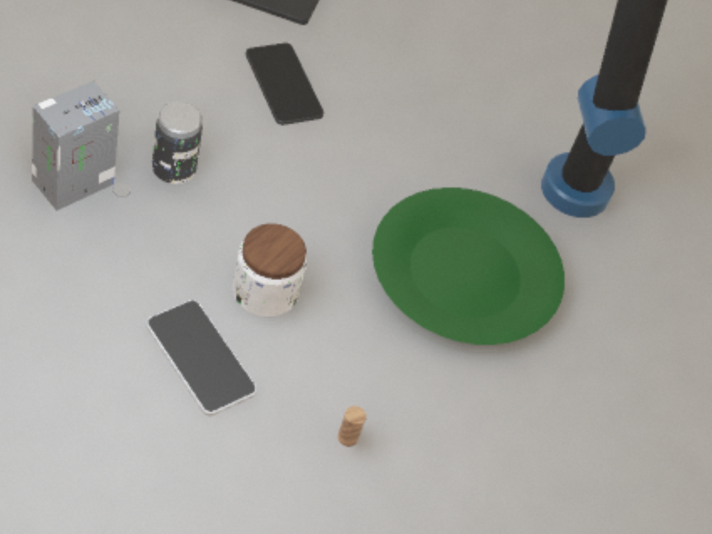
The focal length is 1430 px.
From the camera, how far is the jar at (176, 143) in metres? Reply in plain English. Seen from the camera, the jar at (176, 143) lies at a depth of 1.88 m.
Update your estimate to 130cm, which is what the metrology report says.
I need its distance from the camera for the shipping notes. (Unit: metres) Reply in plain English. The jar at (176, 143) is at a depth of 1.3 m.
